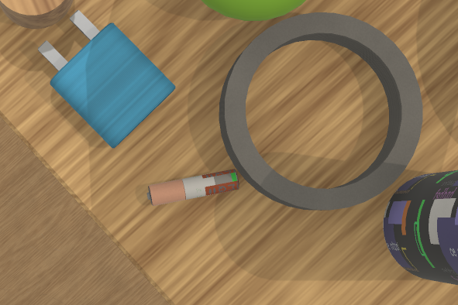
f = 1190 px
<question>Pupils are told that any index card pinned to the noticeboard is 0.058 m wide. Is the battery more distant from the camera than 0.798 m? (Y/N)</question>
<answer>N.</answer>
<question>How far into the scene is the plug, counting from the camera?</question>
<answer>~0.577 m.</answer>
